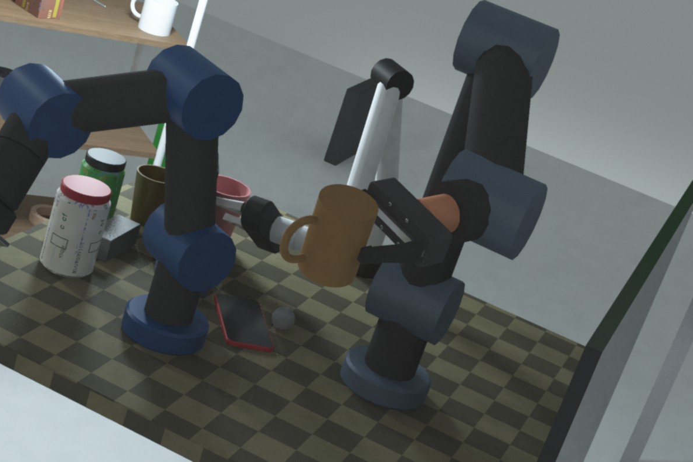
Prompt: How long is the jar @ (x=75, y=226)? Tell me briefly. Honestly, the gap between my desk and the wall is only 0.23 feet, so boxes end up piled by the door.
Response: My estimate is 0.5 feet.

